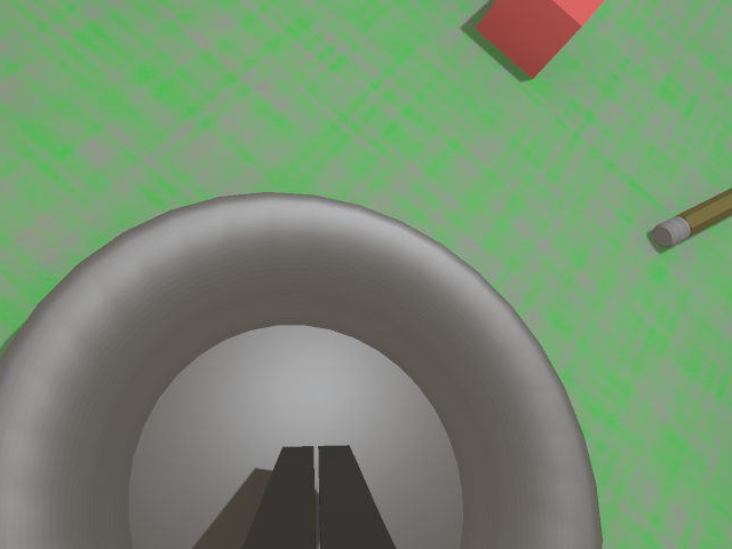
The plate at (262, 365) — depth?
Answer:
180 millimeters
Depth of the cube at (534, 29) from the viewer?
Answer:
255 millimeters
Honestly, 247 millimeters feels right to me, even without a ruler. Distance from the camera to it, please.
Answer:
255 millimeters
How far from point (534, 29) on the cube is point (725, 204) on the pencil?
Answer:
96 millimeters
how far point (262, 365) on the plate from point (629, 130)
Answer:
179 millimeters
